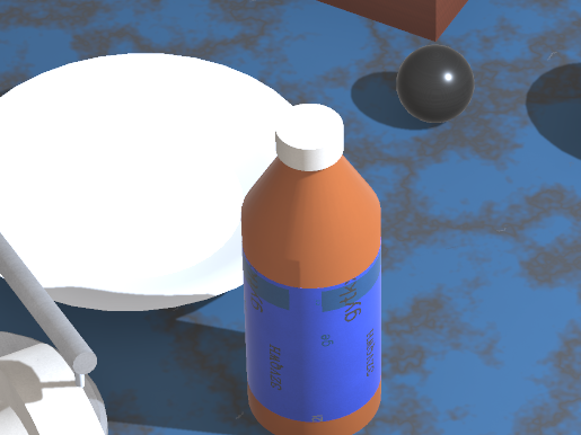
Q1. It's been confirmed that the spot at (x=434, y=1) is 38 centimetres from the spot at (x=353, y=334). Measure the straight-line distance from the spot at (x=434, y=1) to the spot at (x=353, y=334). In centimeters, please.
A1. 38 centimetres

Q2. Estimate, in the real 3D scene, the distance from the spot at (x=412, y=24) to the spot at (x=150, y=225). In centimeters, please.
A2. approx. 26 centimetres

